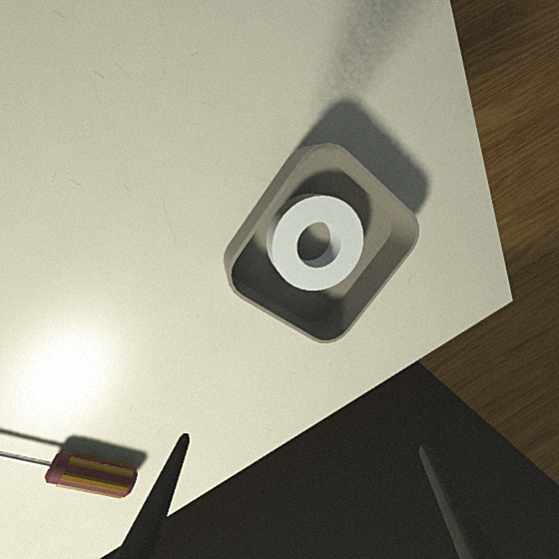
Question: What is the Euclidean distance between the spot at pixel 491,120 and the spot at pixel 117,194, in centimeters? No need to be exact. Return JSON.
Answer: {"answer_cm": 125}

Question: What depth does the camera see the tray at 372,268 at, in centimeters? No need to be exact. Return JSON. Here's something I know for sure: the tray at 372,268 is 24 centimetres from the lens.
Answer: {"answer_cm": 24}

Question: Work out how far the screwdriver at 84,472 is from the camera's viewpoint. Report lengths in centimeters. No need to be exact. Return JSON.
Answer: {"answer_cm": 23}

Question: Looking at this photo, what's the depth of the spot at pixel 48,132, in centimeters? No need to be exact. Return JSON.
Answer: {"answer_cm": 17}

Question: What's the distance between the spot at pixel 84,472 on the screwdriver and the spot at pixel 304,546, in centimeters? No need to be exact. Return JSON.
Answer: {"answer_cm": 46}

